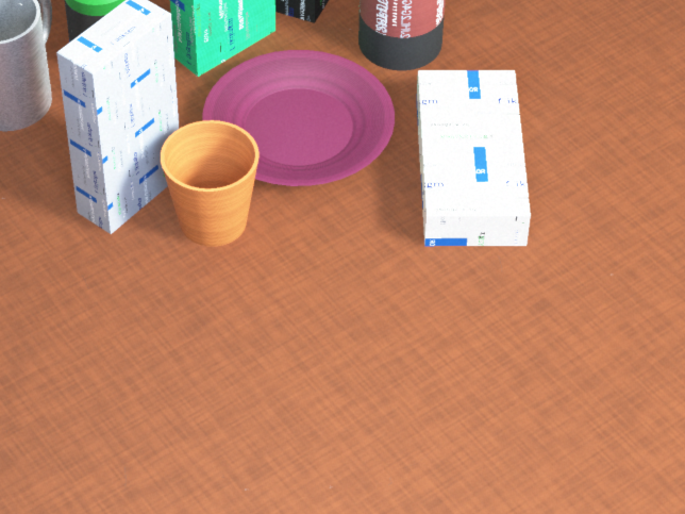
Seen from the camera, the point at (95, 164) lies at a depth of 159 cm.
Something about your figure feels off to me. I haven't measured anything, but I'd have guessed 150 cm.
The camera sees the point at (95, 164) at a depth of 159 cm.
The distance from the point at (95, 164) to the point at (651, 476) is 50 cm.
